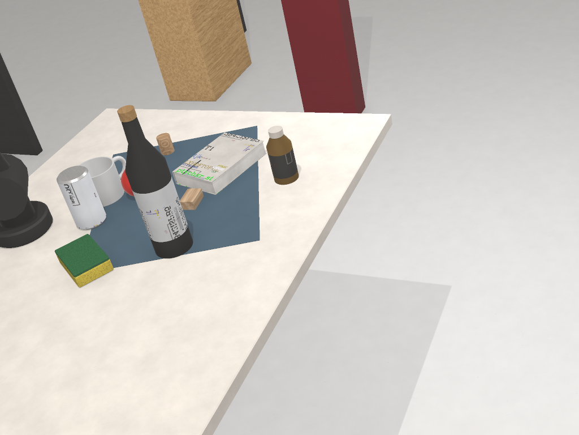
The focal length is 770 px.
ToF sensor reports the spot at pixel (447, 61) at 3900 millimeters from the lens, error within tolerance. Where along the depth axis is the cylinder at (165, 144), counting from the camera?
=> 1799 millimeters.
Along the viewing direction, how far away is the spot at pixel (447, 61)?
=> 3900 millimeters.
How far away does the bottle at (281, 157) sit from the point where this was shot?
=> 1567 millimeters.
